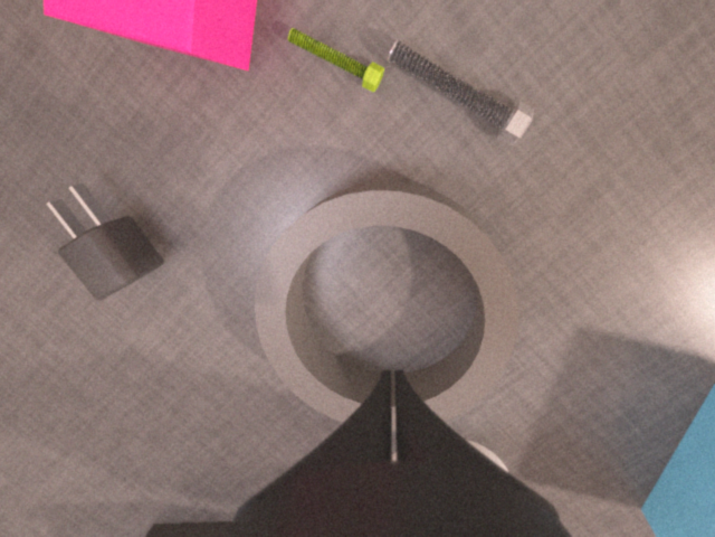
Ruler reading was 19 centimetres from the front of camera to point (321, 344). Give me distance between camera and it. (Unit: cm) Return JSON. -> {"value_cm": 19}
